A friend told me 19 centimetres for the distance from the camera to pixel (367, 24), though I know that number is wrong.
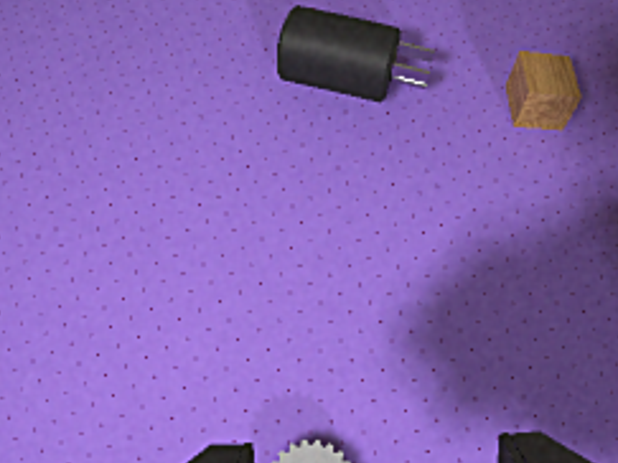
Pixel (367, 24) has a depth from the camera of 24.9 centimetres.
